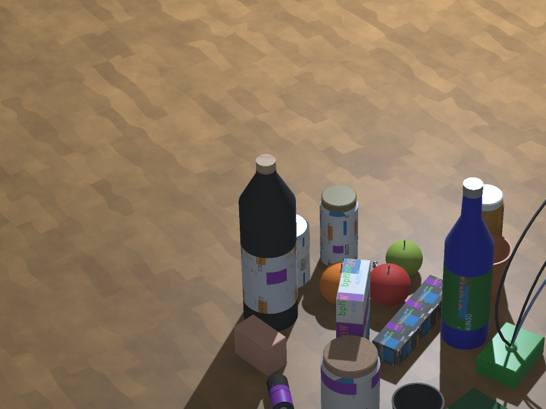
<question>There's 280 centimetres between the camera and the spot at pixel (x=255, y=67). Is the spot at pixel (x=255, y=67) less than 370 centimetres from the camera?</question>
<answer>Yep</answer>
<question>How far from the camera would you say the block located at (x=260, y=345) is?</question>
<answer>223 centimetres</answer>
